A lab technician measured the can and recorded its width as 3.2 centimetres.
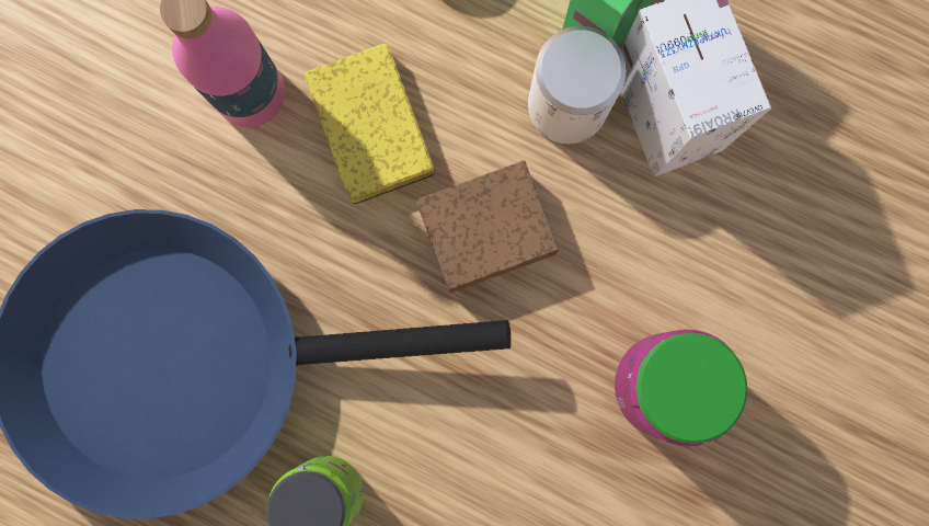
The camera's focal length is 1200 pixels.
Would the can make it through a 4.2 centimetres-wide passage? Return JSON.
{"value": true}
